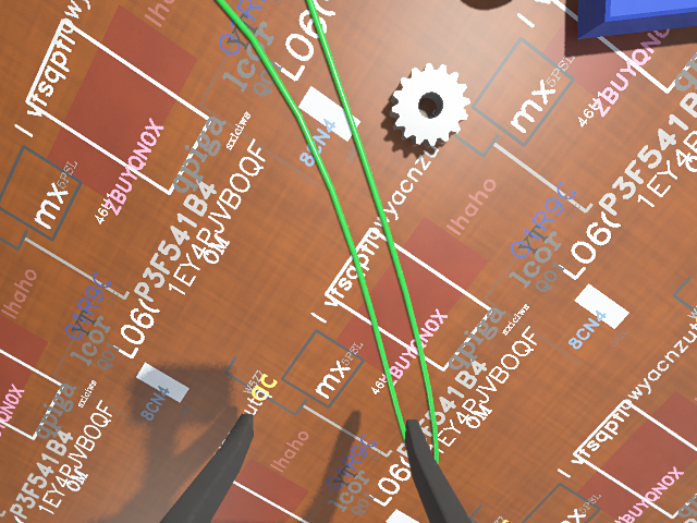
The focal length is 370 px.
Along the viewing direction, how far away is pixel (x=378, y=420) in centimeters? Approx. 25 cm
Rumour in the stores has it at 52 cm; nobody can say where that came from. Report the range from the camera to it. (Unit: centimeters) Approx. 25 cm
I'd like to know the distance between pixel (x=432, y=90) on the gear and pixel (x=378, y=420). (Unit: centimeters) Approx. 20.4 cm
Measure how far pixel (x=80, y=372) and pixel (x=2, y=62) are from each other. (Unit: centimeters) Approx. 18.8 cm
